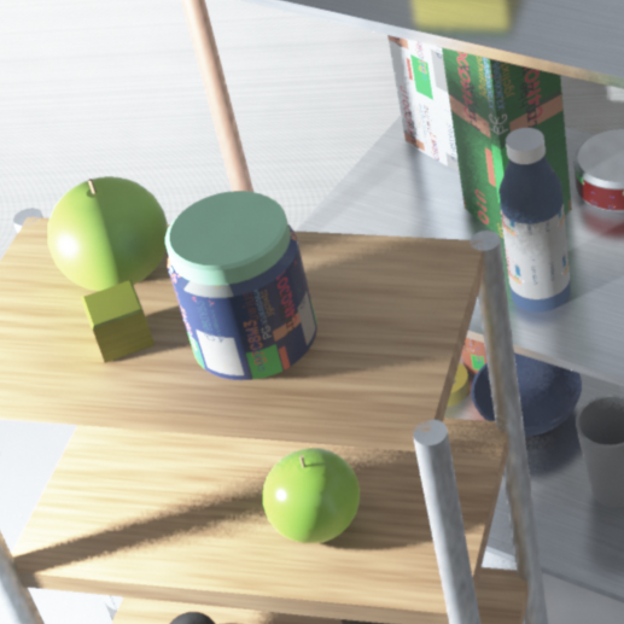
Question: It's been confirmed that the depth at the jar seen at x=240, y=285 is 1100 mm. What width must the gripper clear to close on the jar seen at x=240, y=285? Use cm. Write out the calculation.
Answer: Distance from the camera = 110.0 cm (from the question)
Opposite edges: (180, 304), (303, 266)
Size in pixels = sqrt((303 - 180)^2 + (304 - 266)^2) = 129 px
Focal length ≈ 1550 px
Actual size = distance from the camera * size in pixels / focal length = 110.0 * 129 / 1550 = 9.2 cm
